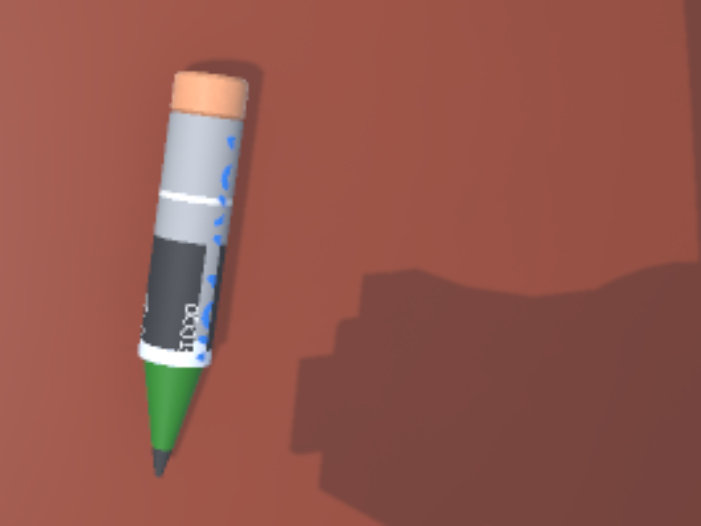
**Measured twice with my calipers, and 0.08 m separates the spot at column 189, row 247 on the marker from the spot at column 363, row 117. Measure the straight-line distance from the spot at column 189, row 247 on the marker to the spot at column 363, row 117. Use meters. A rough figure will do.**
0.08

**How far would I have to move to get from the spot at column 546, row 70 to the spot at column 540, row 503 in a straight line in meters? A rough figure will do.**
0.16

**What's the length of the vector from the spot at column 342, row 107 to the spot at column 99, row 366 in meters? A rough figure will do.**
0.12

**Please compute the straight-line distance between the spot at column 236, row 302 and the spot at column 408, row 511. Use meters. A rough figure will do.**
0.1

